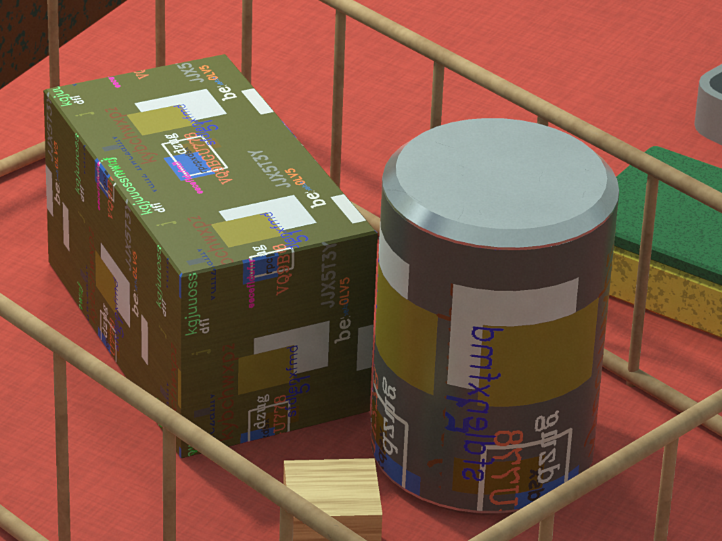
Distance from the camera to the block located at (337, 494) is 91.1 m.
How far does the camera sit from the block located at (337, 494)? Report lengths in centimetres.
About 91.1 cm, going by the photo. Is 91.1 m a typo?
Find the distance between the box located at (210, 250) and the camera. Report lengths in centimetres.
94.2 cm
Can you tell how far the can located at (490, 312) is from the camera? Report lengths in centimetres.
90.2 cm
